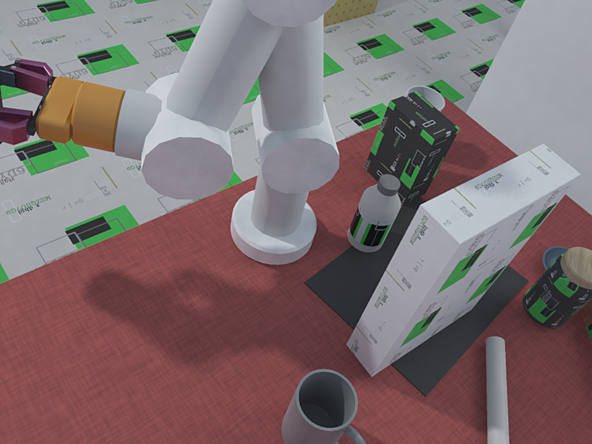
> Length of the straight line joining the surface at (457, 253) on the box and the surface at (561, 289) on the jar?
32.3 centimetres
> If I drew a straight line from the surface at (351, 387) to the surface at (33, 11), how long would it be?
227.1 centimetres
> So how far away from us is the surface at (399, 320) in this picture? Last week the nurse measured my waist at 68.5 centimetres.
62.5 centimetres
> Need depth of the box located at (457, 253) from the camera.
52.4 centimetres
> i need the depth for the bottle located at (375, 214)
78.8 centimetres
